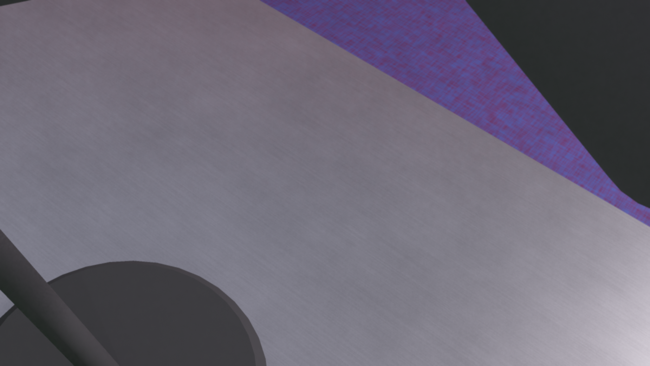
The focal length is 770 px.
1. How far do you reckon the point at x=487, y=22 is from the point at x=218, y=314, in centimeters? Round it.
20 cm
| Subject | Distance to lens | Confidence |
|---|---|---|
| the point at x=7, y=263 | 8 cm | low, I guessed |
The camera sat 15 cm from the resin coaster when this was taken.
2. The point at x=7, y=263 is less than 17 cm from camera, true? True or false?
false
